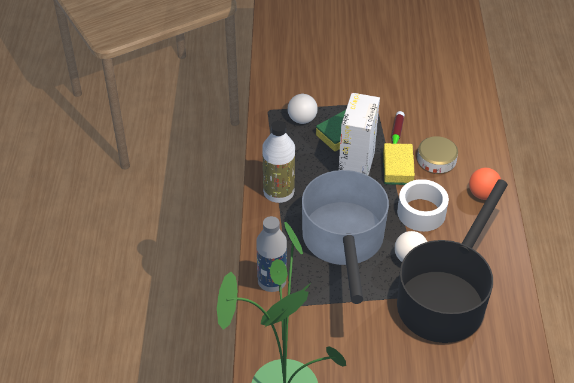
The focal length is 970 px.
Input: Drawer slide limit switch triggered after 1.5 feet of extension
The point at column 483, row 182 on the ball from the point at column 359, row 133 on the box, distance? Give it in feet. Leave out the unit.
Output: 0.9
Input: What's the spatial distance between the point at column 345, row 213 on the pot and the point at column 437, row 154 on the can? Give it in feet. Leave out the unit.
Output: 0.8
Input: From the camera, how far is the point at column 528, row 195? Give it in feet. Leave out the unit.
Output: 9.5
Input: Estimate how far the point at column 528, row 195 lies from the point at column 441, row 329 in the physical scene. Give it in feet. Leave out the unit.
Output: 4.1
